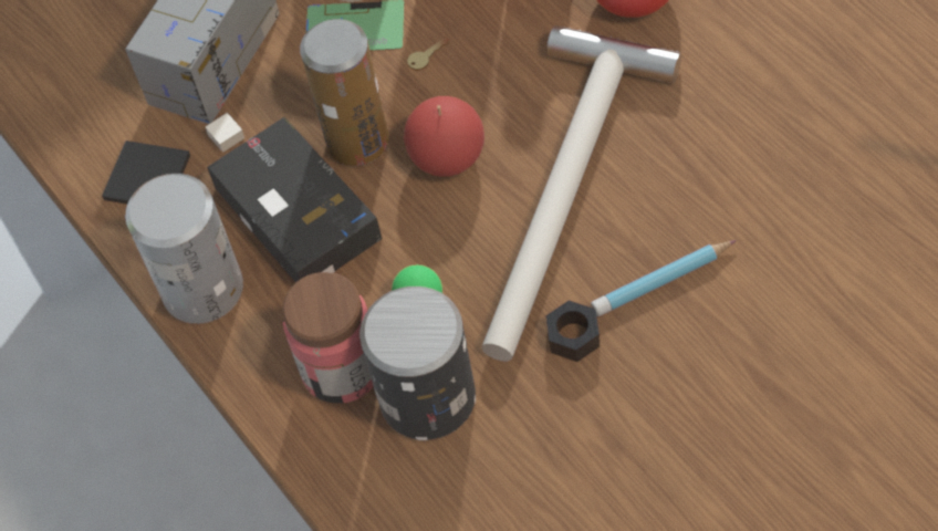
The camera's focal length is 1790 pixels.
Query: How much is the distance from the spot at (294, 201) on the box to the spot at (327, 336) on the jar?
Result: 0.6 ft
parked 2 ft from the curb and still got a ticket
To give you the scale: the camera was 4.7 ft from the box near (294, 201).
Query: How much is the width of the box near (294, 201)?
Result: 0.3 ft
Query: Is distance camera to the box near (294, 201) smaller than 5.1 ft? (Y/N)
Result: Y
